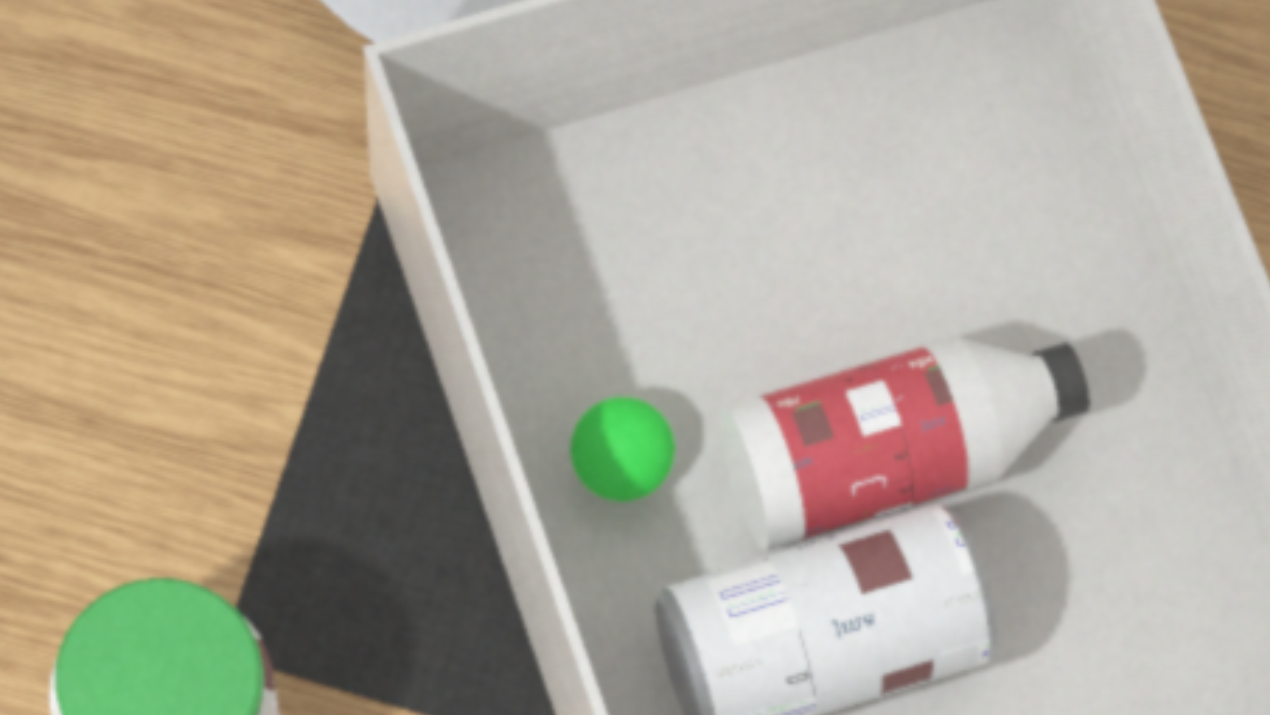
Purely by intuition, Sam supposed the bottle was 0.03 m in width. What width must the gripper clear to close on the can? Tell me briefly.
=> Probably around 0.06 m.
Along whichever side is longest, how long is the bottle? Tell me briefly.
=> around 0.15 m
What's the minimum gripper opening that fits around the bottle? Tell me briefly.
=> roughly 0.06 m
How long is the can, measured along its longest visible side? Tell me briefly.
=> About 0.13 m.
